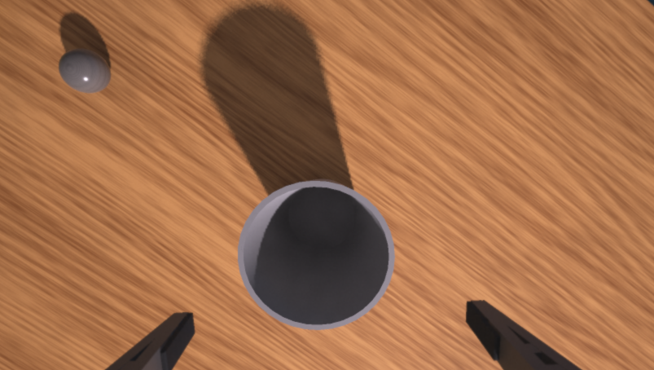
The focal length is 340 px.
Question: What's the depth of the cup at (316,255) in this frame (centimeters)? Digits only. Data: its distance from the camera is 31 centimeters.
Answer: 31

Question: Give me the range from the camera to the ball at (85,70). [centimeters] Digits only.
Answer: 27.3

